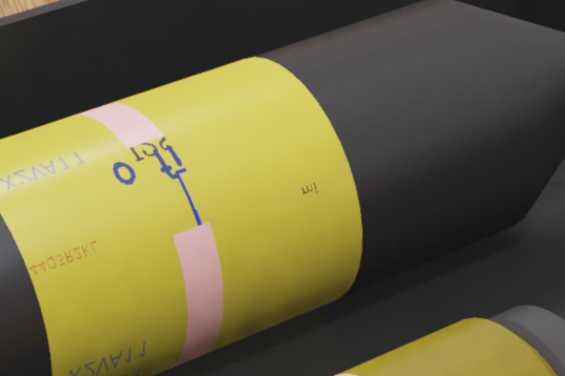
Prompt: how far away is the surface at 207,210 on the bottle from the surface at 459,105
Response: 10.2 cm.

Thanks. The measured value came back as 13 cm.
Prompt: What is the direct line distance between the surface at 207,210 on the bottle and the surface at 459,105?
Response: 13 cm.

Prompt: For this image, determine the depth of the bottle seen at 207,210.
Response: 80.1 cm.

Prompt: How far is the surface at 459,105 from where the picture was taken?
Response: 86.2 cm.

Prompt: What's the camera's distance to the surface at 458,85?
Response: 86.5 cm.

